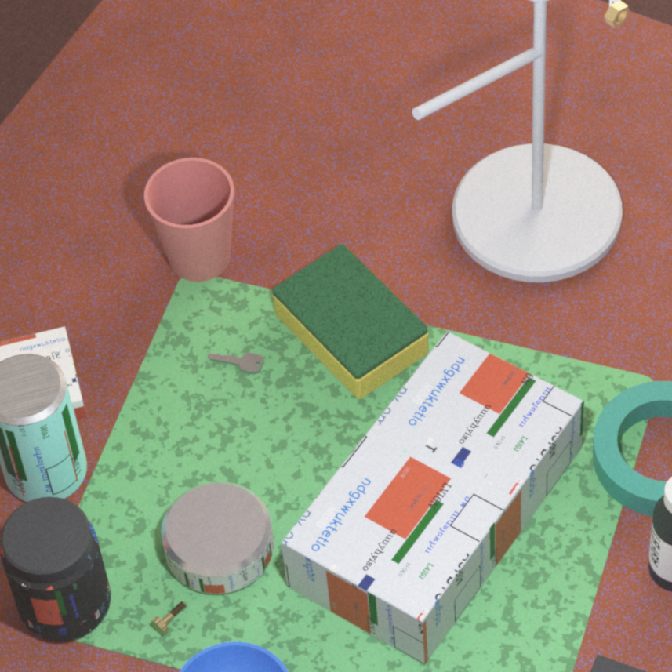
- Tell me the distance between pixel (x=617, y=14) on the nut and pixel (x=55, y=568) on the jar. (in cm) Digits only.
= 57
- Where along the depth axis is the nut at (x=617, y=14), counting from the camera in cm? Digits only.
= 175
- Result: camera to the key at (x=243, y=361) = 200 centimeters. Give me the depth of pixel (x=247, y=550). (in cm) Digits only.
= 186
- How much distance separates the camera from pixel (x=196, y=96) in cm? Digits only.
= 217
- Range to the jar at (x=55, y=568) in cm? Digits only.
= 178
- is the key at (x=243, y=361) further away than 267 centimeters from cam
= No.
